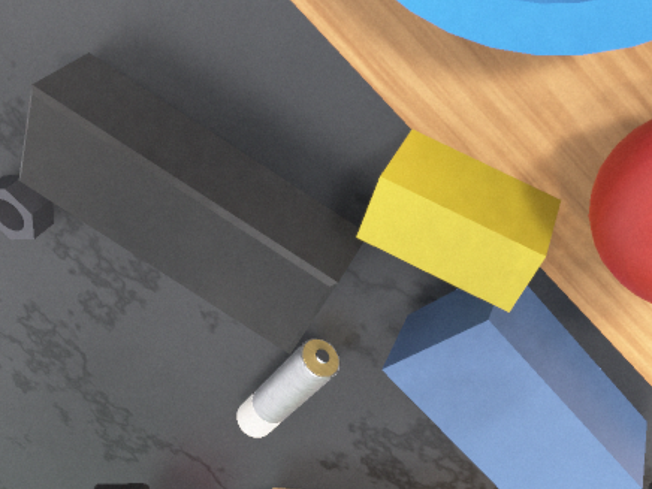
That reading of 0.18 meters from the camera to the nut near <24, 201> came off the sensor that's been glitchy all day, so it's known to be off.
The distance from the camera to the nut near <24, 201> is 0.234 meters.
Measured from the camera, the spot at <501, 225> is 0.153 meters away.
